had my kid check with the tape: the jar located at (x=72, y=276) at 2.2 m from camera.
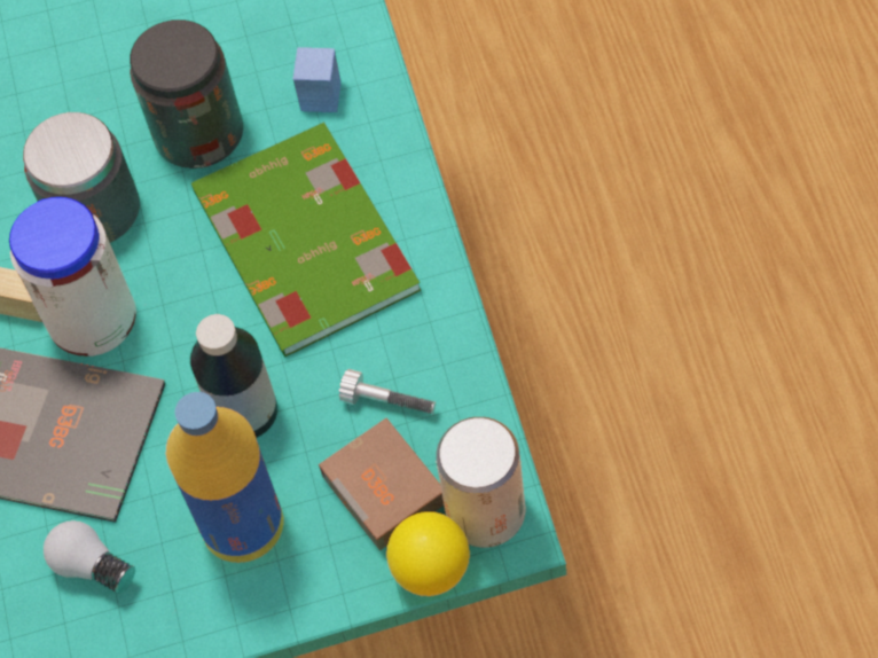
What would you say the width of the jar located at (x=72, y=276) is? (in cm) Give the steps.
Distance = 220.0 cm (from the question)
Edge pixels: (30, 297), (114, 255)
Size in the image = √((114 - 30)² + (297 - 255)²) = 94 px
Focal length ≈ 2030 px
Real size = distance × size in the image / focal length = 220.0 × 94 / 2030 = 10.2 cm
